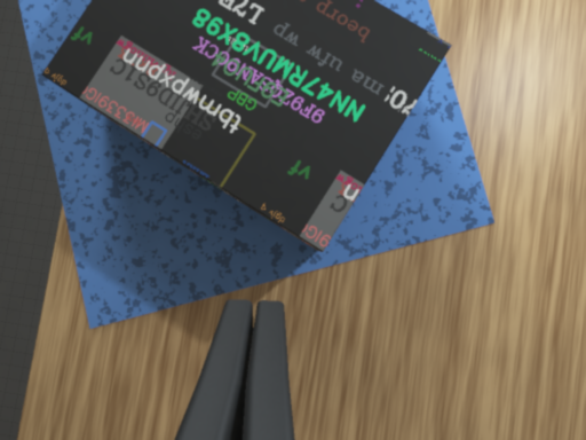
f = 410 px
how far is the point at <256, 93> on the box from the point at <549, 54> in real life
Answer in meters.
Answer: 0.276 m or so.
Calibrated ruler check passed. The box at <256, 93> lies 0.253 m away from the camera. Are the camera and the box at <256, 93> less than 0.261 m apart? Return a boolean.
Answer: true
